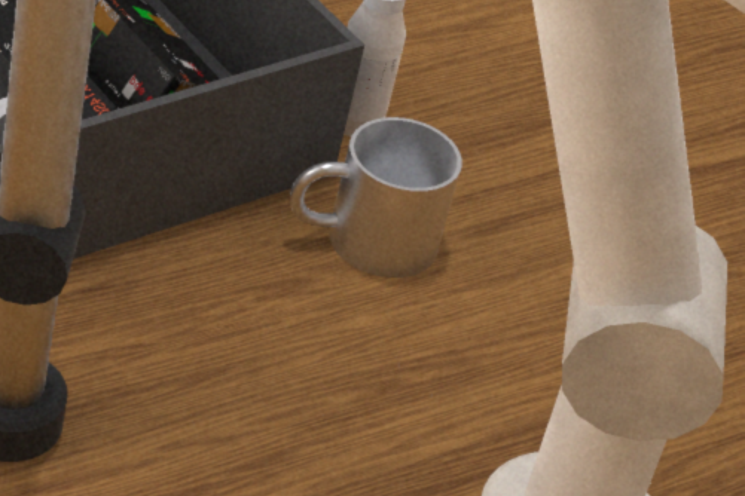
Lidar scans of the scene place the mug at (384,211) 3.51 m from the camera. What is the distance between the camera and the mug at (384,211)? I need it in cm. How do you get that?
Distance ≈ 351.0 cm (given)
So the depth is 351.0 cm.
